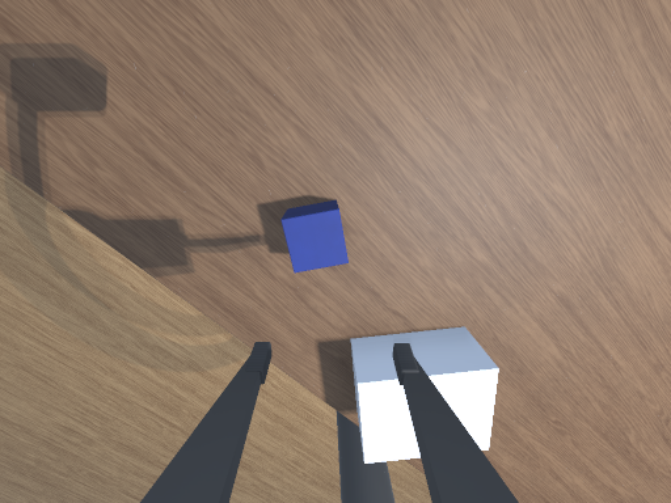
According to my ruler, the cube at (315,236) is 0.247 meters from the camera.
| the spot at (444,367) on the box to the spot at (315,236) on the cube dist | 0.187 meters |
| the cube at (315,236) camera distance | 0.247 meters |
